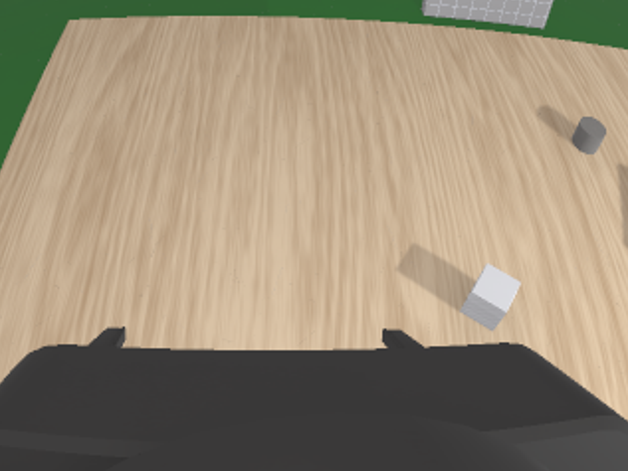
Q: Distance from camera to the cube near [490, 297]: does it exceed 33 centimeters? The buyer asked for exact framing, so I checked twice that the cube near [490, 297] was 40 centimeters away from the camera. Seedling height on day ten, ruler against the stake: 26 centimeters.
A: yes
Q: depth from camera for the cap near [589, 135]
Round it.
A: 53 centimeters
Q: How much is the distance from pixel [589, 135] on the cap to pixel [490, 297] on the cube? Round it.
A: 24 centimeters
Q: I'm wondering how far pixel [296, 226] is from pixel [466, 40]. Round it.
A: 35 centimeters
